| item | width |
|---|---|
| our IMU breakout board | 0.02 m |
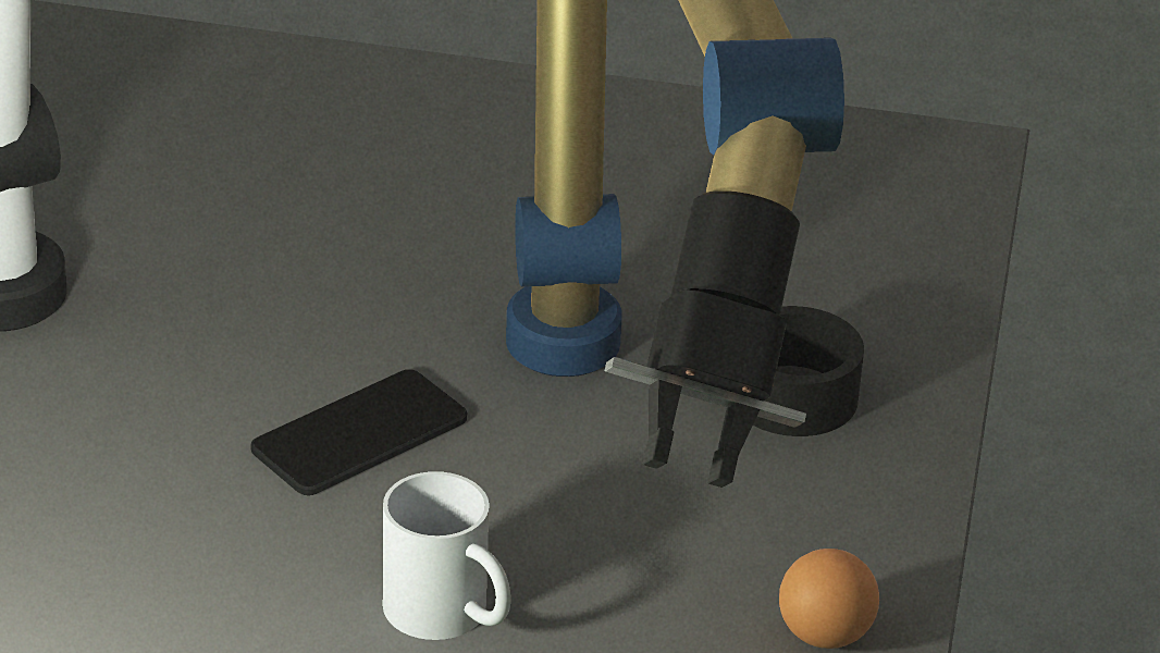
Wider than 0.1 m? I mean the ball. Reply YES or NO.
NO.
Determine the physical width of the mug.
0.08 m.
